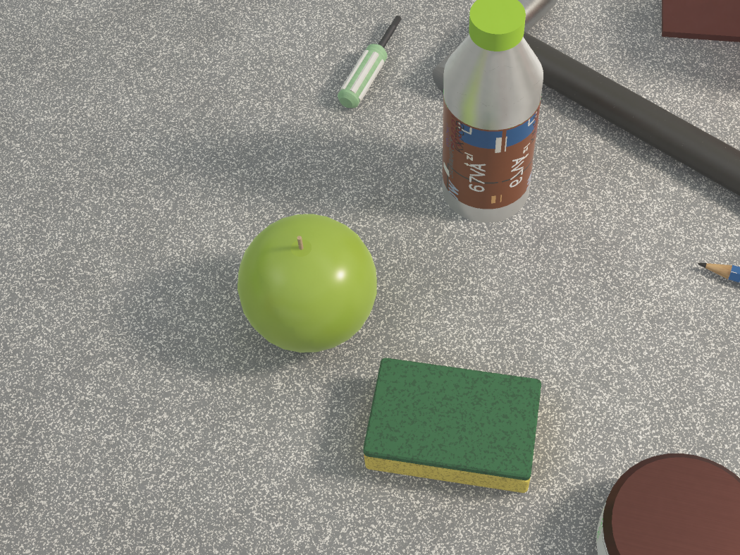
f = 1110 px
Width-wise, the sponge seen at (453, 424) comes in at 63 millimeters.
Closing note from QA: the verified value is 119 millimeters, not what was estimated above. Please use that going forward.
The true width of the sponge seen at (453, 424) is 119 millimeters.
